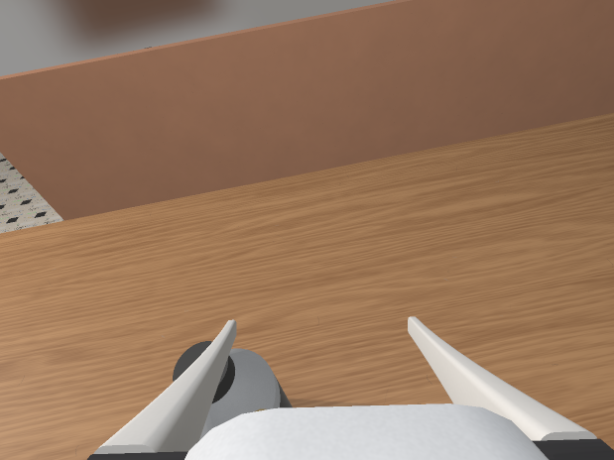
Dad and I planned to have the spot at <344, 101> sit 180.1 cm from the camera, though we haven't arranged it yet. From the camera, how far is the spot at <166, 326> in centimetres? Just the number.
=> 36.8
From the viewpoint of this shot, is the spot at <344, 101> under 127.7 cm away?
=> yes
